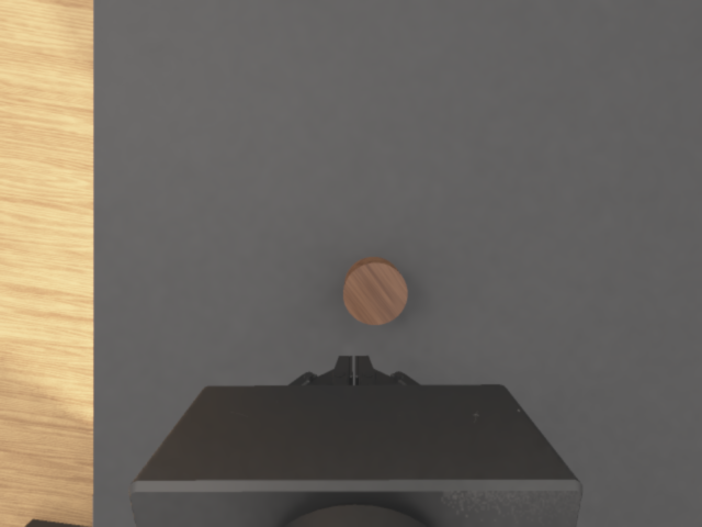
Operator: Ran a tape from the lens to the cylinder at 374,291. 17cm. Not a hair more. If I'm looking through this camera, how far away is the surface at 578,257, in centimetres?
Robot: Roughly 18.7cm
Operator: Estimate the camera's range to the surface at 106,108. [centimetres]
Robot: Roughly 17.5cm
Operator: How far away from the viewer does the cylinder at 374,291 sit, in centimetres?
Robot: 17cm
